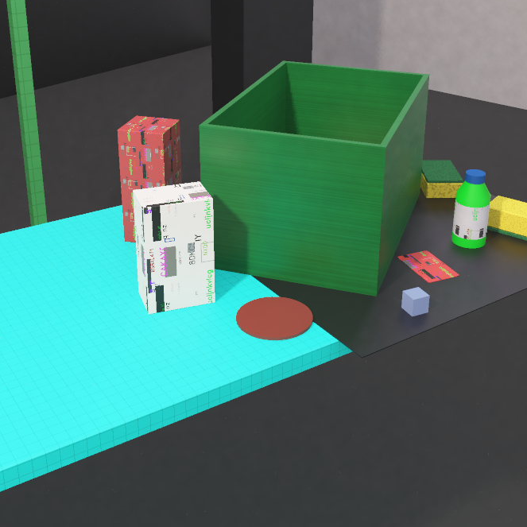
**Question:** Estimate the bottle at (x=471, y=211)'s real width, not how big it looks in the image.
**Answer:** roughly 5.1 cm

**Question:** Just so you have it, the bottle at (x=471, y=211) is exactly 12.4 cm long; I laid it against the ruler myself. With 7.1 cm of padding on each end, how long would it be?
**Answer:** 26.6 cm

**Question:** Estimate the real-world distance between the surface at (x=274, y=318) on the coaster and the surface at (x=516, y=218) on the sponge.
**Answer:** roughly 46.1 cm

